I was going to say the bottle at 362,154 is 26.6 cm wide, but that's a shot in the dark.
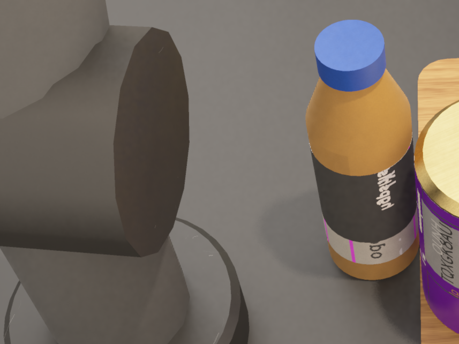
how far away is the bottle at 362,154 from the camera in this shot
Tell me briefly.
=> The distance between the lens and the bottle at 362,154 is 51.6 cm.
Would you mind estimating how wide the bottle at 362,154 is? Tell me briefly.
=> The bottle at 362,154 measures 4.7 cm across.
